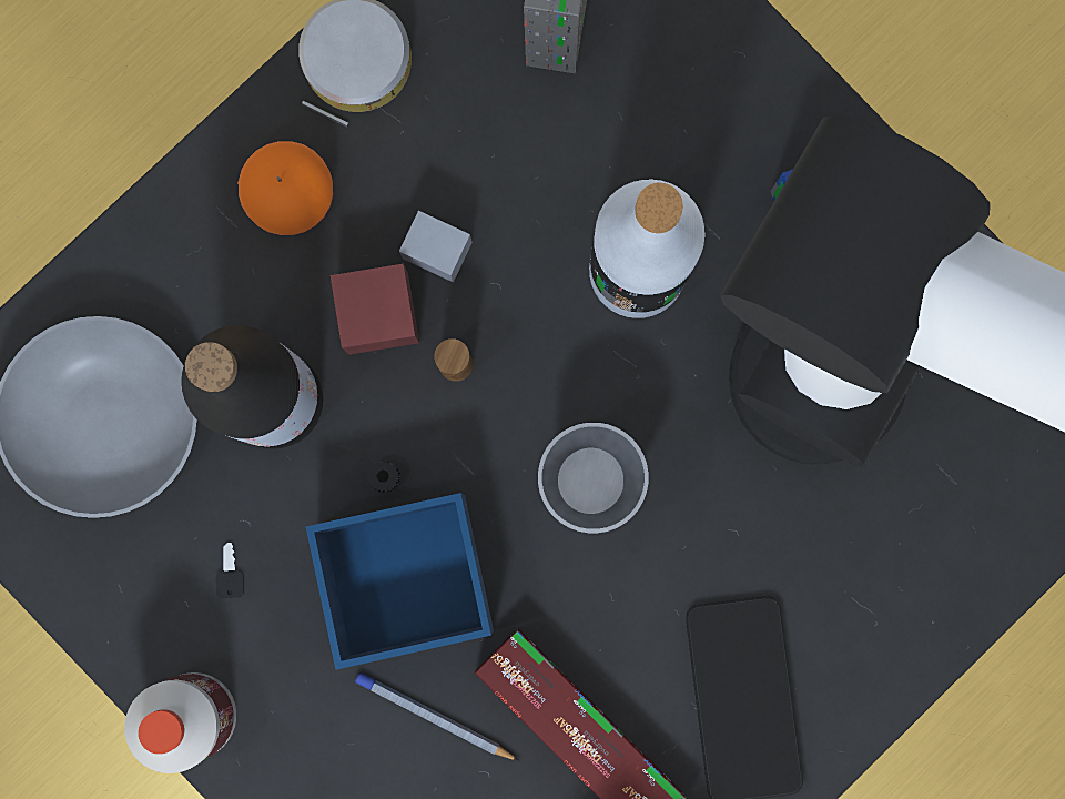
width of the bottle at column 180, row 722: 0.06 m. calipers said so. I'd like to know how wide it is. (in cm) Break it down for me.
Actual span ~ 6.0 cm (as stated)
So the width is 6.0 cm.
